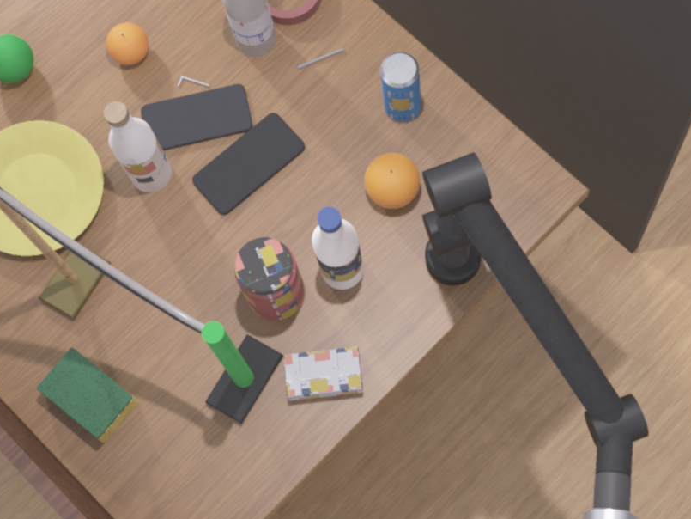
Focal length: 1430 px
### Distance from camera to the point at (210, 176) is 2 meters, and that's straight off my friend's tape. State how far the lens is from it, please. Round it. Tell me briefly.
2 meters.

